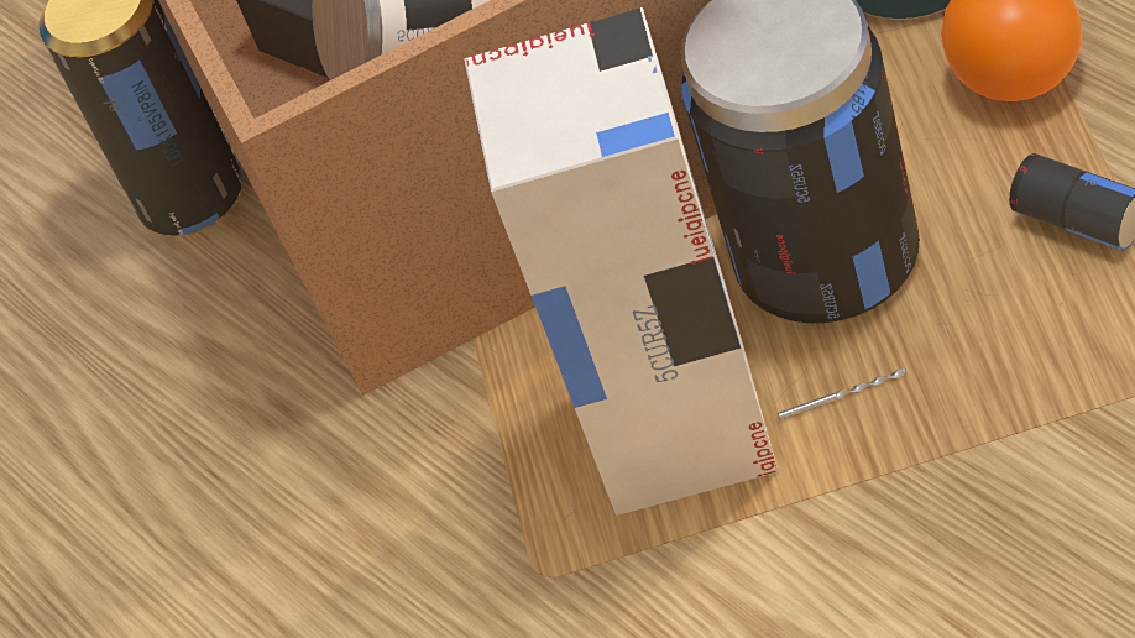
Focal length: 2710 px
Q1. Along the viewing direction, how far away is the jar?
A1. 1045 mm

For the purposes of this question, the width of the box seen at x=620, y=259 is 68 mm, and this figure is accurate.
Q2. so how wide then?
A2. 68 mm

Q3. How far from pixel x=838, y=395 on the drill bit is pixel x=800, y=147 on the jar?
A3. 119 mm

